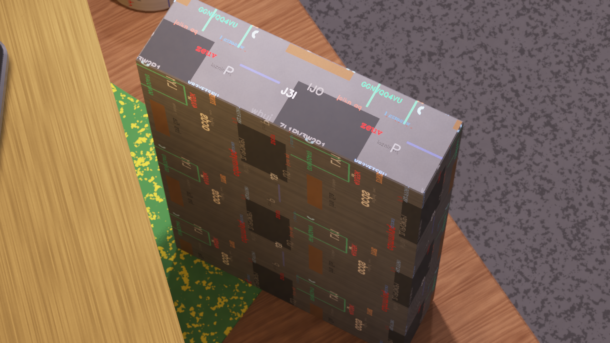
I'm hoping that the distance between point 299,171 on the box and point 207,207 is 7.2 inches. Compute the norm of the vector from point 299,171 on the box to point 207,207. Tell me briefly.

The distance is about 6 inches.

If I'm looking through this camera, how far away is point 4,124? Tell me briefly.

Close to 31.7 inches.

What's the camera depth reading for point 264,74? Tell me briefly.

Around 37.6 inches.

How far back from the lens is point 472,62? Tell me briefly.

78.8 inches.

